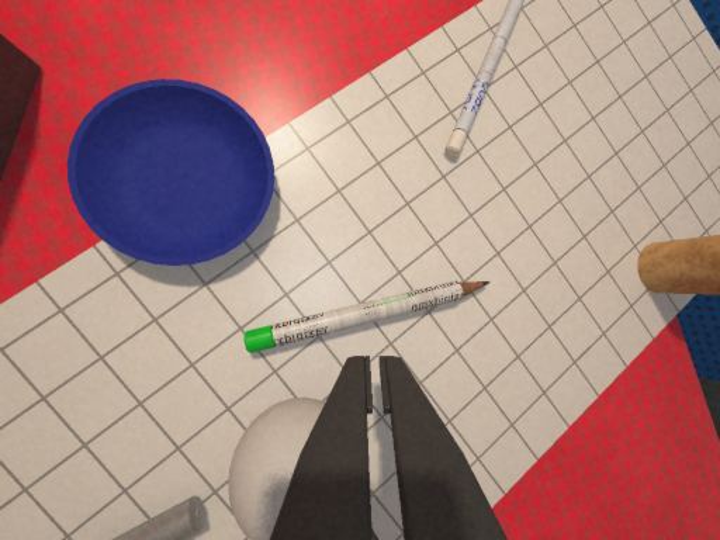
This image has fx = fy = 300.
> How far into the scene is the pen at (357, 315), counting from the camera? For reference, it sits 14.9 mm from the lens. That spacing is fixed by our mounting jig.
It looks closer to 14.9 cm, so I'd double-check that 14.9 mm.
